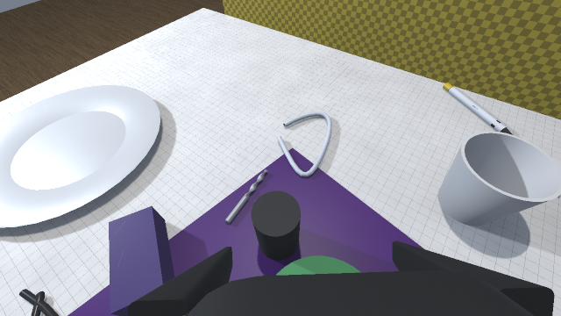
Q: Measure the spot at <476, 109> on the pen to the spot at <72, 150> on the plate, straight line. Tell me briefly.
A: About 597 mm apart.
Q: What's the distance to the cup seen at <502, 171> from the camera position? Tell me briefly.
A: The depth is 266 mm.
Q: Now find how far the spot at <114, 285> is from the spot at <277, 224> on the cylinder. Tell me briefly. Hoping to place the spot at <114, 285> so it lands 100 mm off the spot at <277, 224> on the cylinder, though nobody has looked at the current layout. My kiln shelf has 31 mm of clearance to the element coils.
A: My estimate is 149 mm.
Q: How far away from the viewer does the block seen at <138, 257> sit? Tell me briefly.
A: Maybe 225 mm.
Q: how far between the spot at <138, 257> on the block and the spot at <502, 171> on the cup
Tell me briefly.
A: Estimated: 378 mm.
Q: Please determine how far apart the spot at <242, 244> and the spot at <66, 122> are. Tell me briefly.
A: Around 358 mm, point to point.
